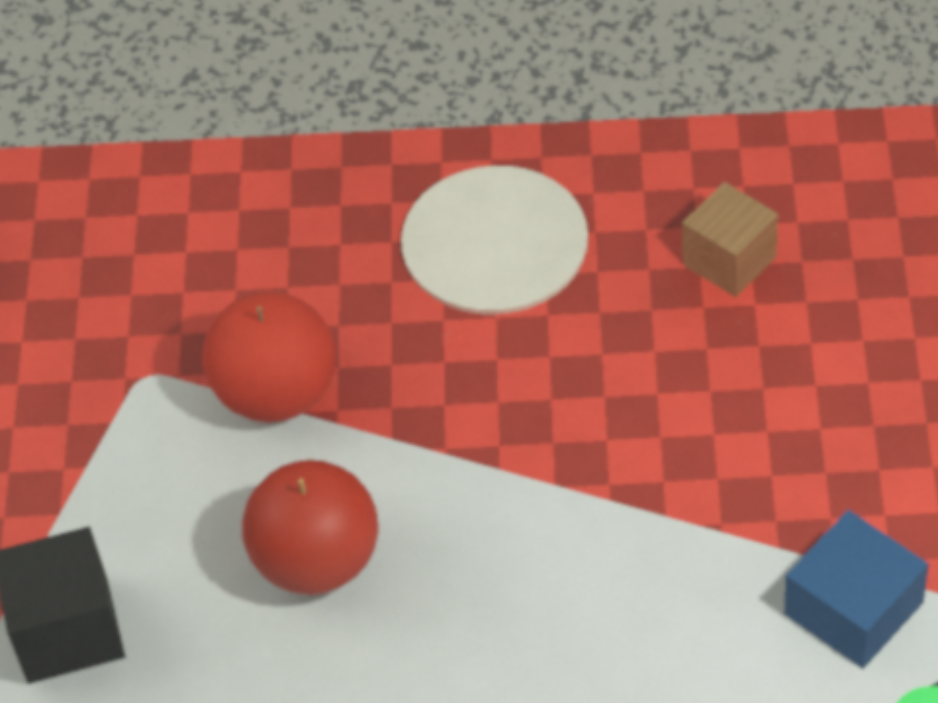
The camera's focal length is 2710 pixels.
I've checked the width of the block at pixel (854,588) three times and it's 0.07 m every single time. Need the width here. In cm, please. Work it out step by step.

Real span = 7.0 cm, as given
There's nothing to calculate: the width is 7.0 cm.
